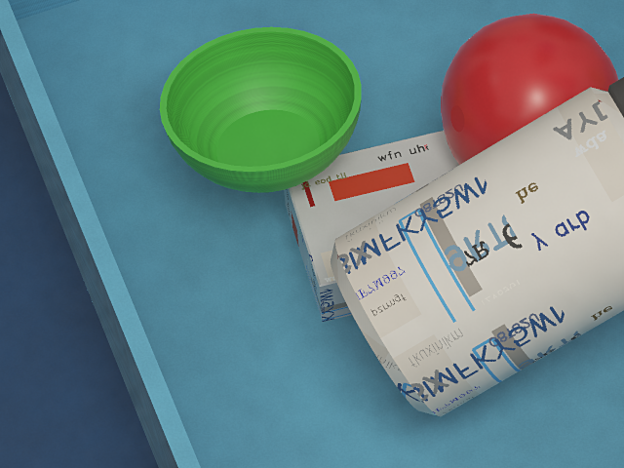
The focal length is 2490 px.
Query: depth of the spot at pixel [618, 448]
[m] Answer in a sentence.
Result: Along the camera's viewing axis, the spot at pixel [618, 448] is 1.053 m out.
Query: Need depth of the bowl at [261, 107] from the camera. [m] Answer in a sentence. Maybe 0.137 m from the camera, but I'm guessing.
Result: Relative to the camera, the bowl at [261, 107] sits at a depth of 1.132 m.
